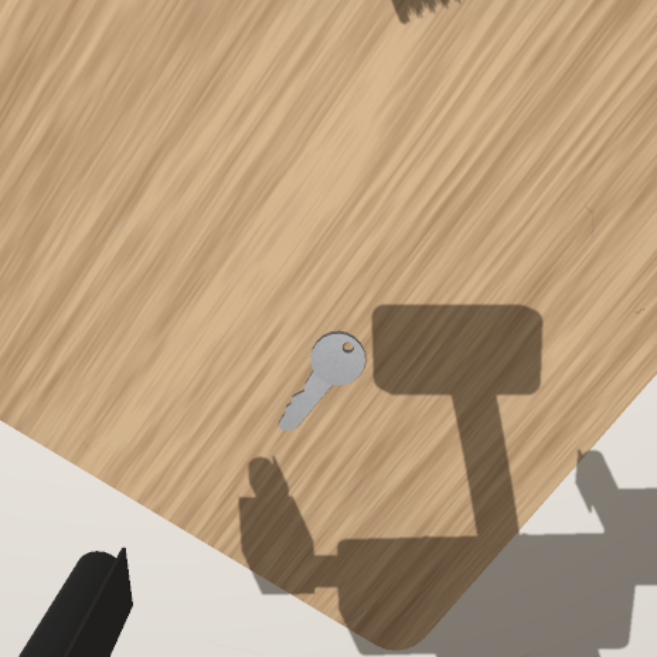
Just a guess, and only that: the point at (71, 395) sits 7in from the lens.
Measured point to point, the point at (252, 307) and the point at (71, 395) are 3in apart.
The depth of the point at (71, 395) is 9in.
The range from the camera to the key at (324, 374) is 9in.
